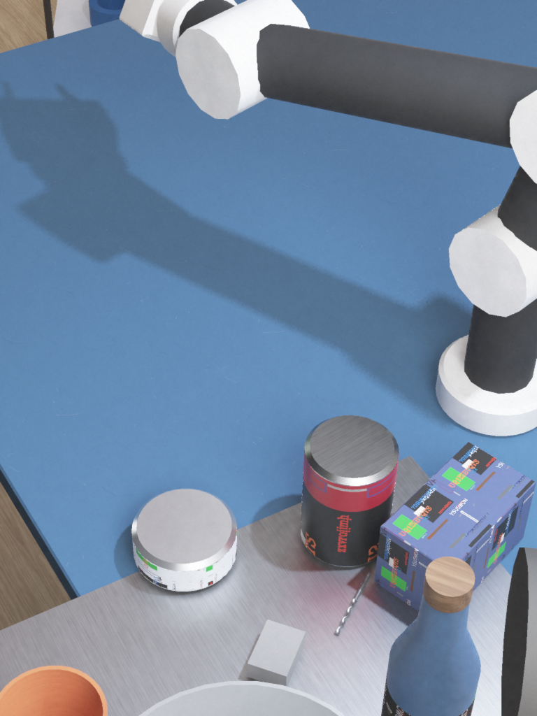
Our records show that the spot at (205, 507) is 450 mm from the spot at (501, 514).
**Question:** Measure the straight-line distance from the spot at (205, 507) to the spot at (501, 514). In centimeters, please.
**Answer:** 45

